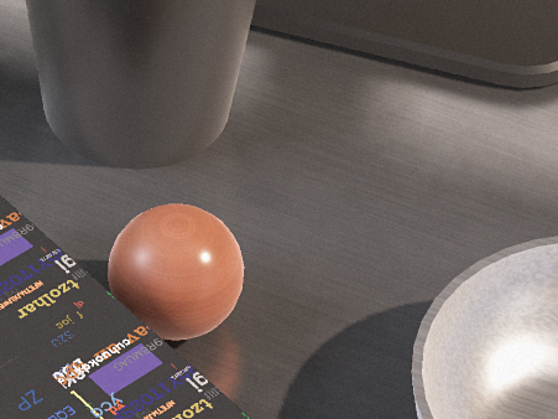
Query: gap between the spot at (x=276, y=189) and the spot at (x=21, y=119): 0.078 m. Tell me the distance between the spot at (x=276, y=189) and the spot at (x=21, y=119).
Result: 0.078 m
